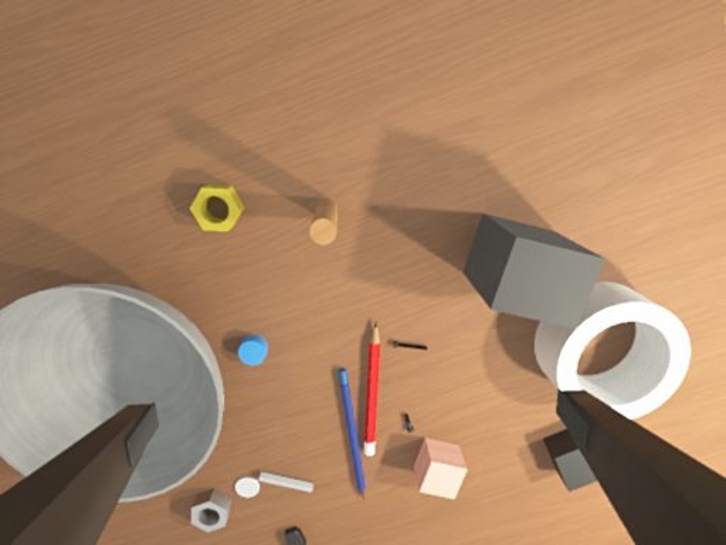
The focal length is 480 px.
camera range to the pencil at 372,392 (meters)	0.419
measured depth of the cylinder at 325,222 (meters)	0.301
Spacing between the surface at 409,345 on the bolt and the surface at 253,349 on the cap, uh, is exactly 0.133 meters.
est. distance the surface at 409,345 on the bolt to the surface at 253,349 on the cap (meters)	0.133
